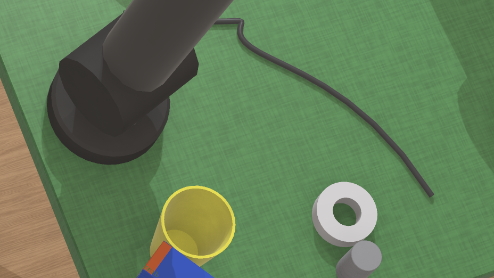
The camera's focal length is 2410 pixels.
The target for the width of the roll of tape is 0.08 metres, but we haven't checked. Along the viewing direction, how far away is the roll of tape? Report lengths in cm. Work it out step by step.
Physical size ≈ 6.7 cm
Endpoints: (322, 192), (366, 236)
Size in pixels = √((366 − 322)² + (236 − 192)²) = 62 px
Distance from the camera = focal length × physical size / size in pixels = 2410 × 6.7 / 62 = 260.4 cm
